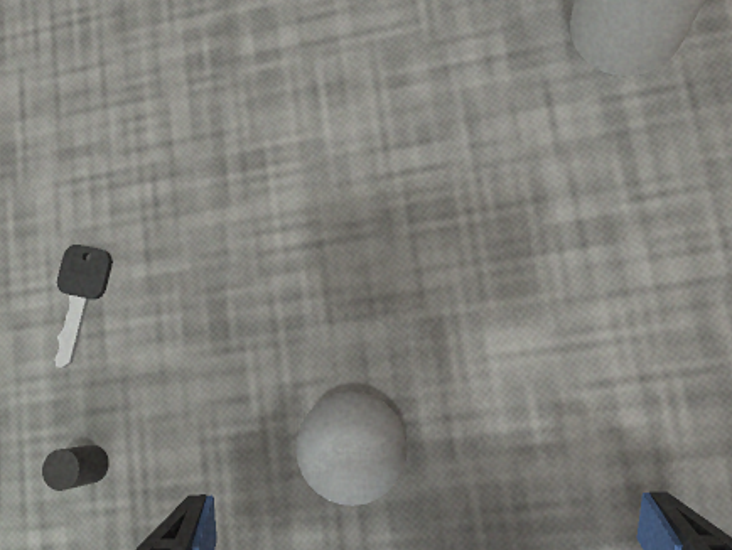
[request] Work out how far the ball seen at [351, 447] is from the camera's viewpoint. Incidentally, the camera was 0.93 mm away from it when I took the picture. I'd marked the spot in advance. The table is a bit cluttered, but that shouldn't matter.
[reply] That 0.93 mm doesn't fit this picture. I'd estimate 250 mm.
